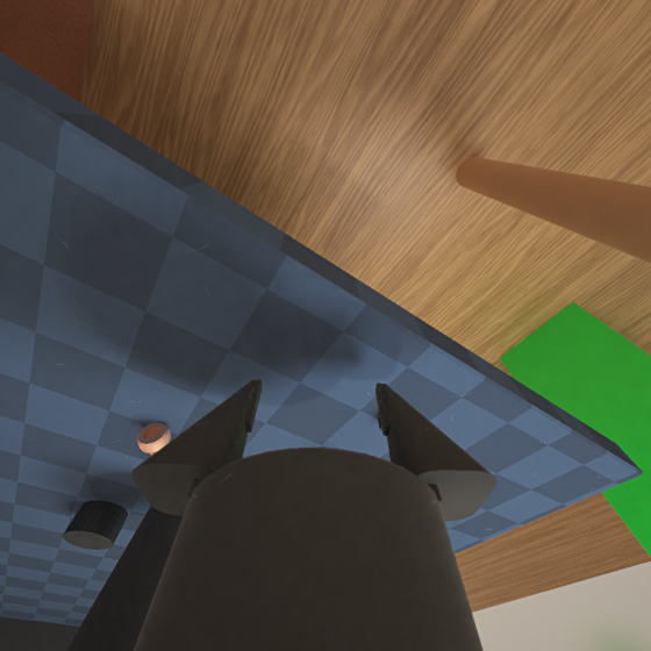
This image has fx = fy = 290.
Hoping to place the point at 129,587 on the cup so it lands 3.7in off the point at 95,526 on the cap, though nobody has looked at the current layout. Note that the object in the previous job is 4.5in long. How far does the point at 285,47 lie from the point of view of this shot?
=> around 30.7in
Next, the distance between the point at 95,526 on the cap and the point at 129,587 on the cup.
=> around 4.1in
